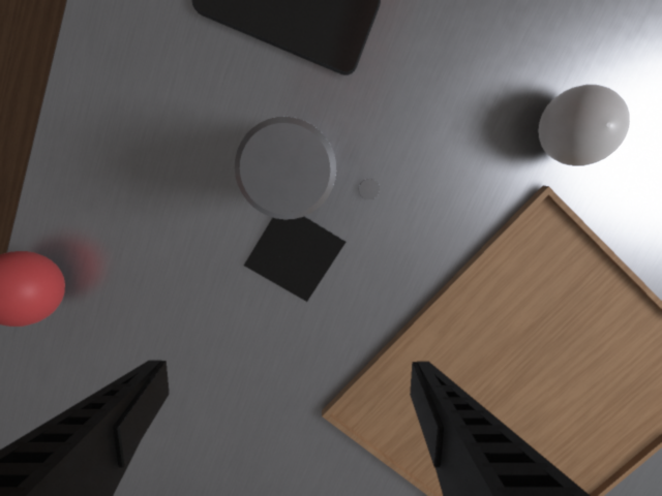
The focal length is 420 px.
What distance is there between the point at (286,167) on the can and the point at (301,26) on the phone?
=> It comes to 0.159 m.
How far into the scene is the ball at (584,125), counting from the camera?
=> Looks like 0.328 m.
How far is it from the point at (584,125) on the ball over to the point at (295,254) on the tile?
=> My estimate is 0.265 m.
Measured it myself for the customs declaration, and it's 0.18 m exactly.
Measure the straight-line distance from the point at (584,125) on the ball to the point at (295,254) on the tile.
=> The answer is 0.18 m.
